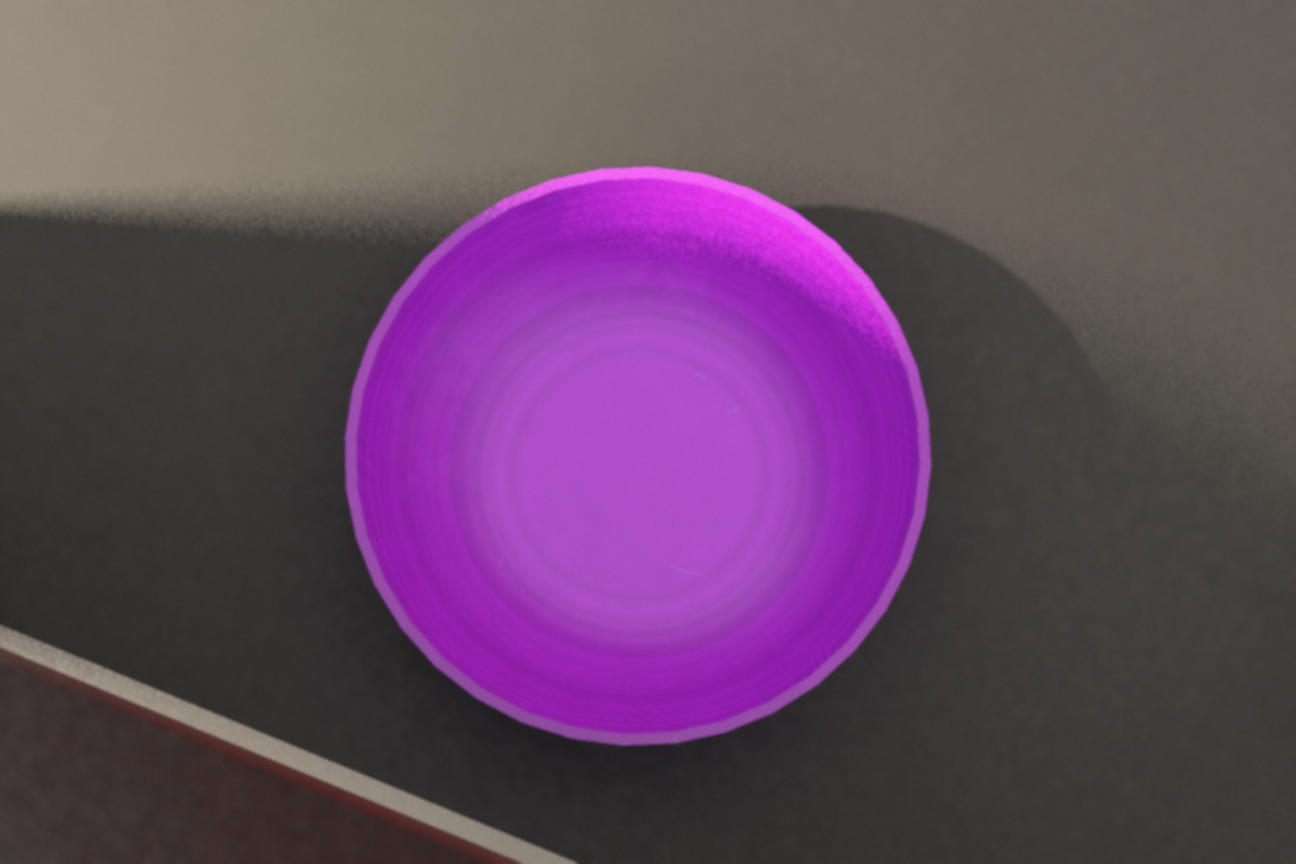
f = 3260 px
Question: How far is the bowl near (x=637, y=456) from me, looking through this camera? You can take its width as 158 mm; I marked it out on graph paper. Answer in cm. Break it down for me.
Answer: Actual span = 15.8 cm (as stated)
Edges: (380, 322), (895, 590)
Span in pixels = √((895 − 380)² + (590 − 322)²) = 581 px
Depth = focal length × actual span / span in pixels = 3260 × 15.8 / 581 = 88.7 cm
